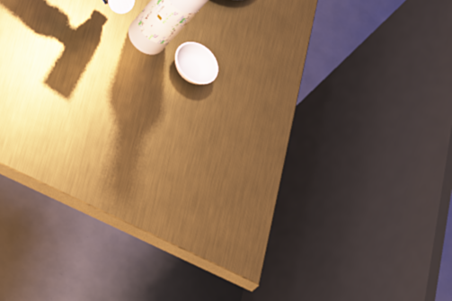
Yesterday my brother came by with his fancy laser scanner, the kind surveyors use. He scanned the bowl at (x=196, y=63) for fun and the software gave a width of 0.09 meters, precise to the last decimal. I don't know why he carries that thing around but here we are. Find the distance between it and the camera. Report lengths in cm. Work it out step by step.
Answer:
True size ≈ 9.0 cm (your figure)
Opposite edges: (179, 47), (212, 80)
Size in pixels = sqrt((212 - 179)^2 + (80 - 47)^2) = 47 px
Focal length ≈ 2440 px
Distance = focal length * true size / size in pixels = 2440 * 9.0 / 47 = 467.2 cm
